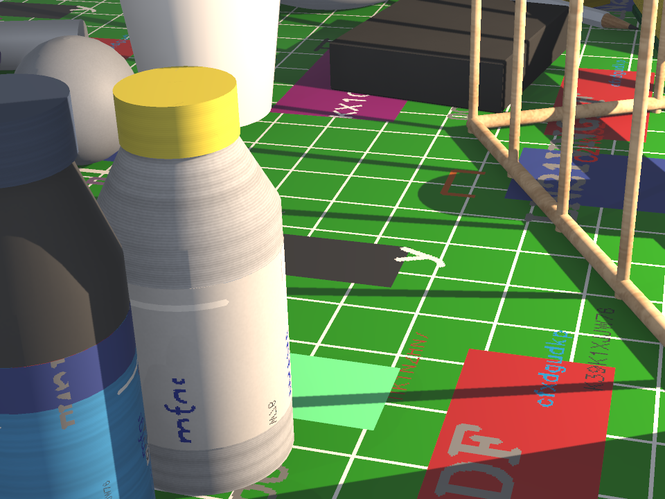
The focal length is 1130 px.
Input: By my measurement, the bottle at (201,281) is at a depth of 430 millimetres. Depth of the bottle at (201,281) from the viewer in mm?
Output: It's 430 millimetres.
